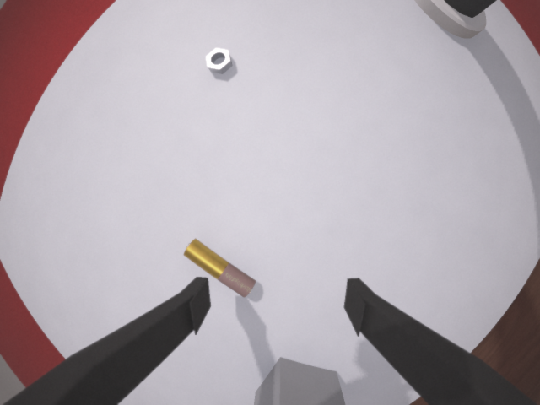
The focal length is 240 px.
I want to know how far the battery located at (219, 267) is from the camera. 14.4 centimetres from the camera.
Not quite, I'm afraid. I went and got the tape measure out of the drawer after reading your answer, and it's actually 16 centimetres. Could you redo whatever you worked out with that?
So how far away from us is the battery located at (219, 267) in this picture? 16 centimetres from the camera.
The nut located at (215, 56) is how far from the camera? The depth is 15.6 centimetres.
